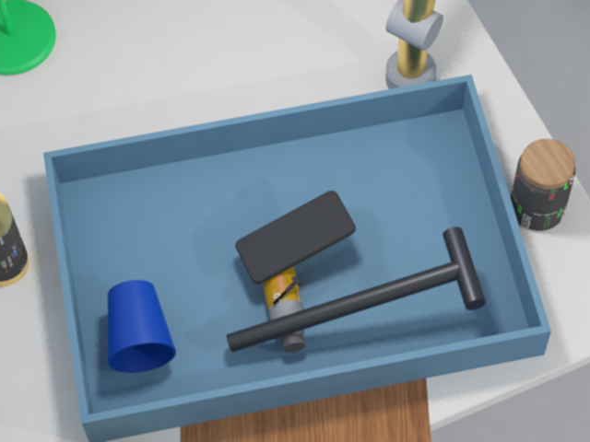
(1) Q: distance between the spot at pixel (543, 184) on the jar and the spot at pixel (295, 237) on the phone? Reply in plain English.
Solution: 0.33 metres or so.
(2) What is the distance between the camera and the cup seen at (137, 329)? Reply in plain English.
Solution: 1.93 metres from the camera.
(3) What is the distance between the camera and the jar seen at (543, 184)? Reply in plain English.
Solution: About 1.97 metres.
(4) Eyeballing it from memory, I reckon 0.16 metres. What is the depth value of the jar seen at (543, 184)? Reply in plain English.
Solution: About 1.97 metres from the camera.
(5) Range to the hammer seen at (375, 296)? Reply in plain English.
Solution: I'd estimate 1.95 metres.
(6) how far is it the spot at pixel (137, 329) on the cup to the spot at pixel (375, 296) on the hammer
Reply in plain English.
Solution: About 0.3 metres, straight-line.
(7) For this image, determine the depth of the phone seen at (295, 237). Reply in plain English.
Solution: It's roughly 2.01 metres from the lens.
